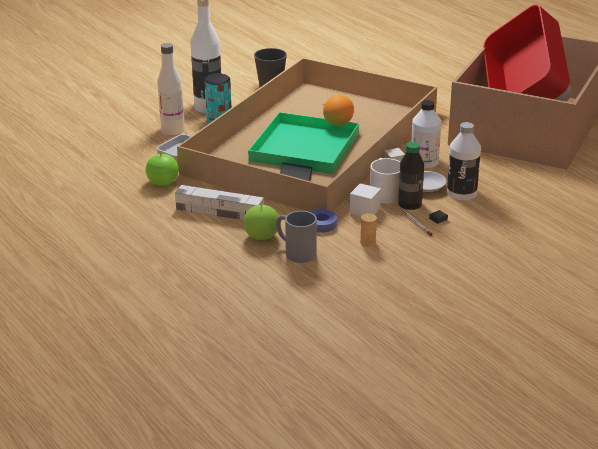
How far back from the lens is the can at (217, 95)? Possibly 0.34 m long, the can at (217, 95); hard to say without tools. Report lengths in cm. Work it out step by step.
True size ≈ 10.7 cm
Opposite edges: (217, 73), (219, 115)
Size in pixels = √((219 - 217)² + (115 - 73)²) = 42 px
Focal length ≈ 1130 px
Depth = focal length × true size / size in pixels = 1130 × 10.7 / 42 = 287.9 cm
